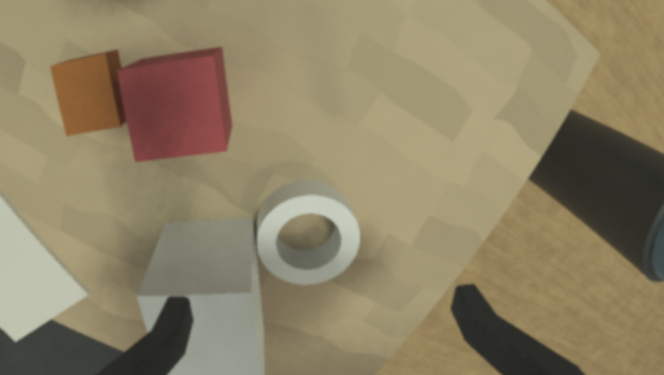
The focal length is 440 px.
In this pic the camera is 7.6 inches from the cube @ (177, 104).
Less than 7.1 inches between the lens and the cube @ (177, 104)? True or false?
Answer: false
